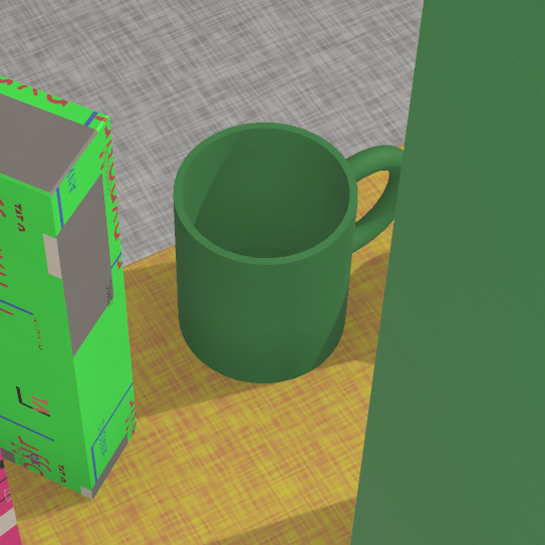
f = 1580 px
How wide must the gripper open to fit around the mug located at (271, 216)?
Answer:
6.8 cm
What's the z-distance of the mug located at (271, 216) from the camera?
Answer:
65.1 cm
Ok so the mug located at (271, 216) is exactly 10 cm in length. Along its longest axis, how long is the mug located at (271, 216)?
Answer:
10 cm
